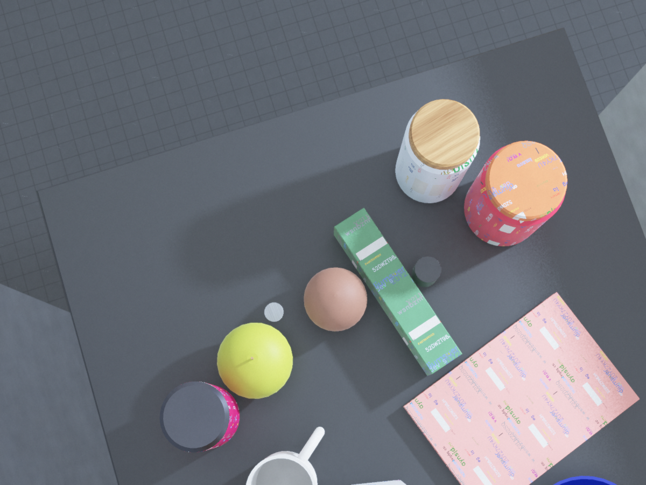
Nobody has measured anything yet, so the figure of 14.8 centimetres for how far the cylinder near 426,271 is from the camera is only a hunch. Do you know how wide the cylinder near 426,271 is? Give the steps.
Distance from the camera: about 103.4 cm
Endpoints: (415, 282), (437, 260)
Apparent span = sqrt((437 - 415)^2 + (282 - 260)^2) = 31 px
Focal length: about 980 px
Physical span = distance from the camera * apparent span / focal length = 103.4 * 31 / 980 = 3.3 cm
